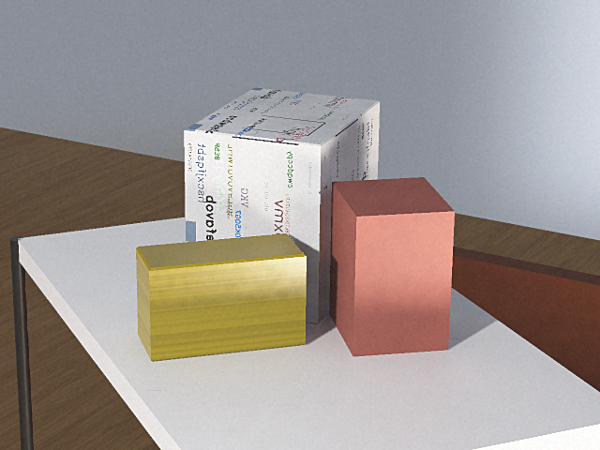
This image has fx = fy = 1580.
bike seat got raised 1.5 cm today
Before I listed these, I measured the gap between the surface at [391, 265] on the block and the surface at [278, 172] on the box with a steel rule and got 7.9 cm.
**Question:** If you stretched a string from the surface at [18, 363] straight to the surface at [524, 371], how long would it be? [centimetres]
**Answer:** approx. 34.4 cm

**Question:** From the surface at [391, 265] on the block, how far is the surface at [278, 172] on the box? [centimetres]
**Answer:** 7.9 cm

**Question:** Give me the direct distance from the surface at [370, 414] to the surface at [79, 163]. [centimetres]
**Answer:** approx. 573.7 cm

